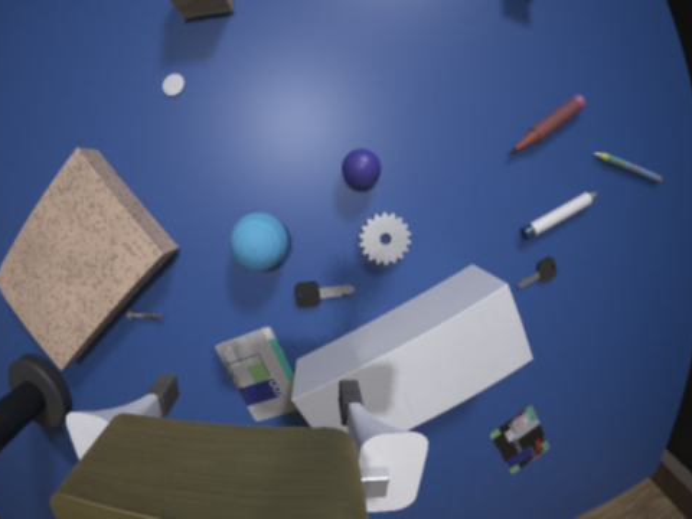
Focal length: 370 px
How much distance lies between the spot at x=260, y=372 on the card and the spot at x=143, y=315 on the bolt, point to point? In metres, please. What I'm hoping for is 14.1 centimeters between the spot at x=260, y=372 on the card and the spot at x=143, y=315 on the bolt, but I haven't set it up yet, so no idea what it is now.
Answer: 0.115 m
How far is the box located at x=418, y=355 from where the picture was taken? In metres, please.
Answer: 0.24 m
